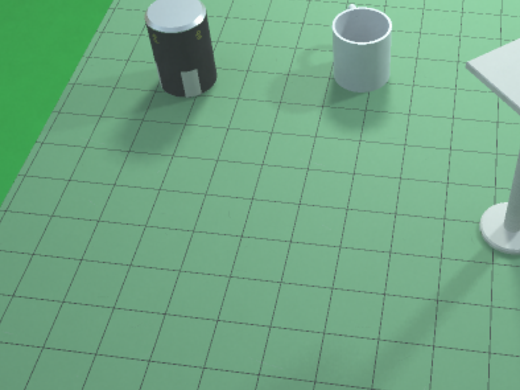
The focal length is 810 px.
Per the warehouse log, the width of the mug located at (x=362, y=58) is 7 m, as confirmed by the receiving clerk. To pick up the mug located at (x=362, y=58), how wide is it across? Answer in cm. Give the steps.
7 m can't be right, so I'll go by the picture.
Distance from the camera: about 100.9 cm
Edge pixels: (333, 48), (390, 48)
Apparent span = 390 - 333 = 57 px
Physical span = distance from the camera * apparent span / focal length = 100.9 * 57 / 810 = 7.1 cm
